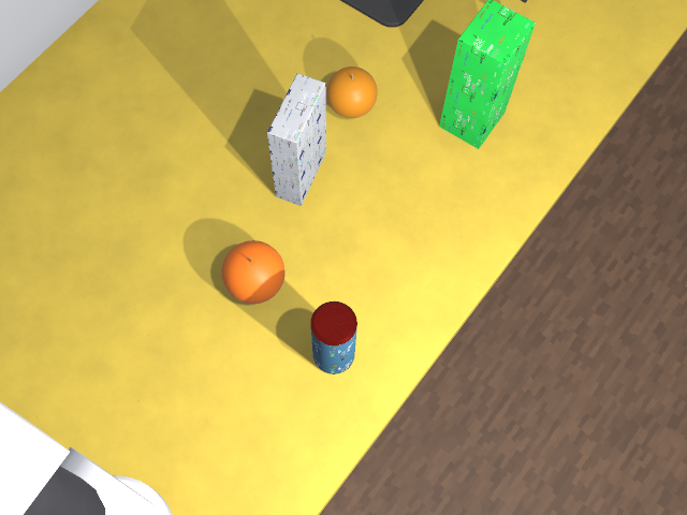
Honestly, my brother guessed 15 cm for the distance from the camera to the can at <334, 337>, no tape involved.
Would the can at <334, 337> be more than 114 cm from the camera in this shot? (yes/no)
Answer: No
